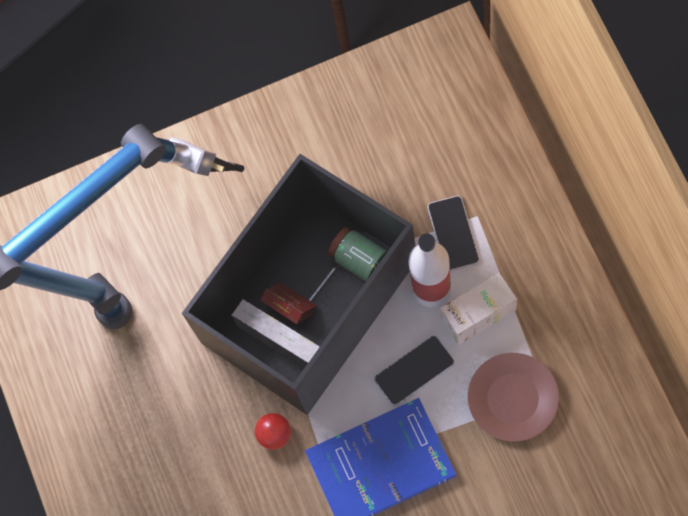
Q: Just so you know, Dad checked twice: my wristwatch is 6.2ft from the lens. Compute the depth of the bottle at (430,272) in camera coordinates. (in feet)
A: 9.8ft
